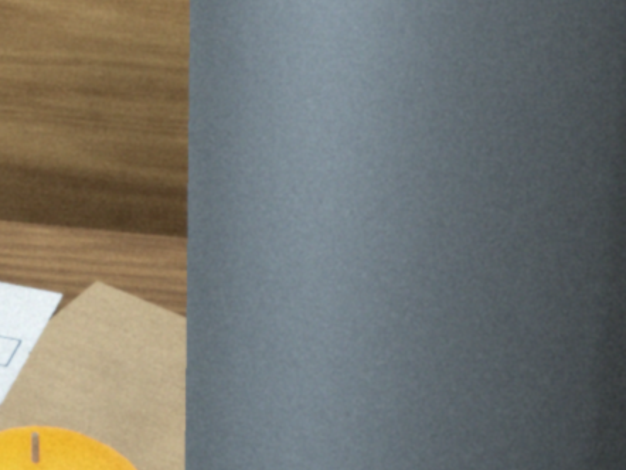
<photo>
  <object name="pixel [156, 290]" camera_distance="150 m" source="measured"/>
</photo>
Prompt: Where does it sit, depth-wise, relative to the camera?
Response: It looks closer to 145.7 cm, so I'd double-check that 150 m.

